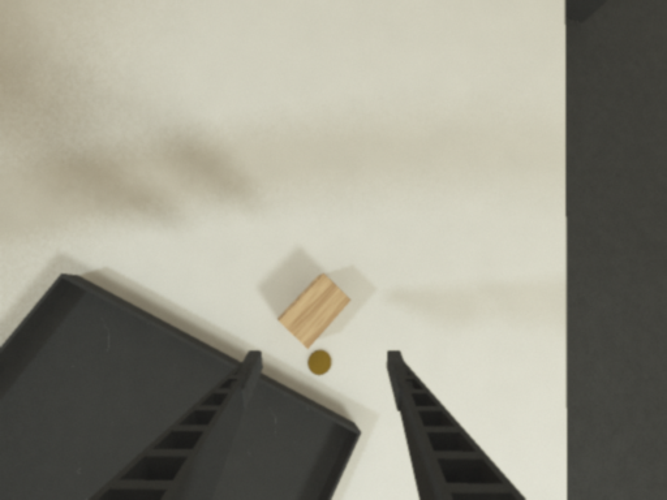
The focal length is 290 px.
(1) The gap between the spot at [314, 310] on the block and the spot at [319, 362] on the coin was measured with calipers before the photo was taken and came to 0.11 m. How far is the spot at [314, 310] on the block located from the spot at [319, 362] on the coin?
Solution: Using the given value, 0.11 m.
